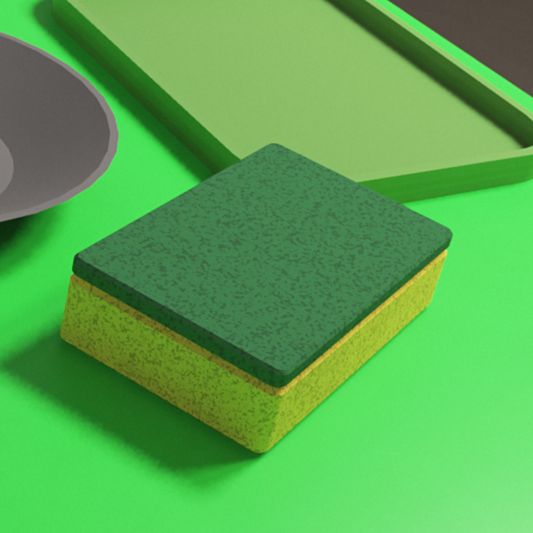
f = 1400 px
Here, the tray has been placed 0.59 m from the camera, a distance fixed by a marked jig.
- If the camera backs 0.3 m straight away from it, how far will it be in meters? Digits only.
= 0.89
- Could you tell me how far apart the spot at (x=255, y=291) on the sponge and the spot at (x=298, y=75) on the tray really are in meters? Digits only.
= 0.214
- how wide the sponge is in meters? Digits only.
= 0.081
